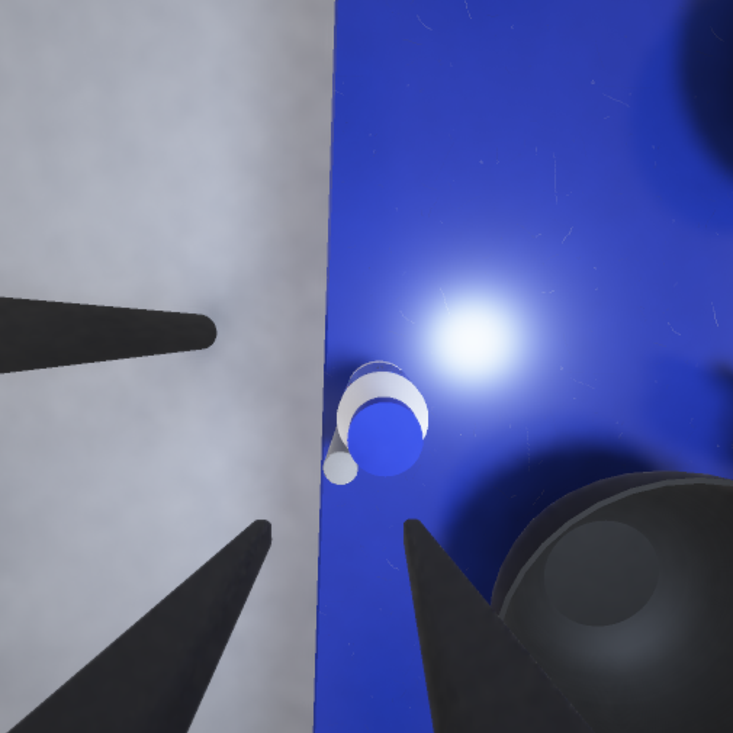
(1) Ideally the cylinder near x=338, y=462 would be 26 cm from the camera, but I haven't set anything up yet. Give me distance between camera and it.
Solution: 19.3 cm
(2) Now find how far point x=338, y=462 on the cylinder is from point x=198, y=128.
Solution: 104.9 cm
